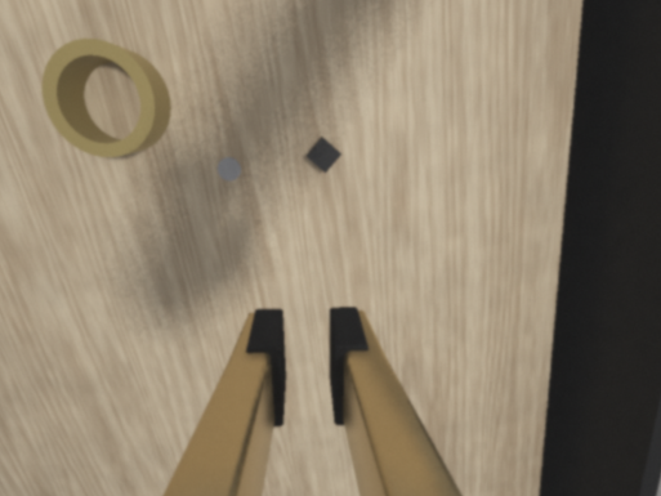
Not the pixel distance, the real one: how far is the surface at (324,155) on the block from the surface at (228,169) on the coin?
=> 107 mm.
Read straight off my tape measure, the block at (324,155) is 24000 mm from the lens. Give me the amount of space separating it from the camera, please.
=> 24000 mm can't be right. It looks like about 388 mm.
